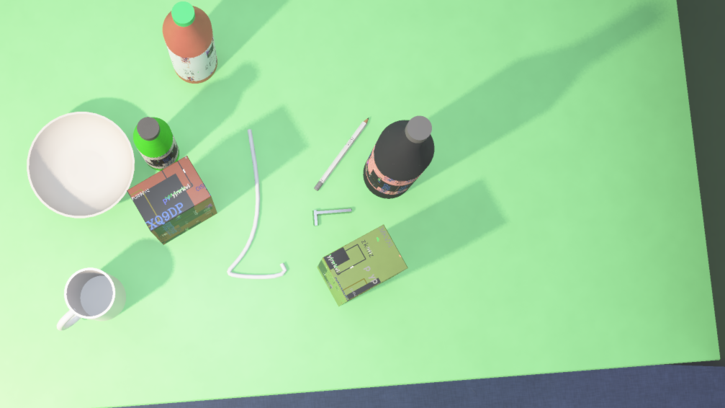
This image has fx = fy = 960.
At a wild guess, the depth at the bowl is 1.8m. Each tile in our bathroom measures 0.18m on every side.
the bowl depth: 1.4m
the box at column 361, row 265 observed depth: 1.3m
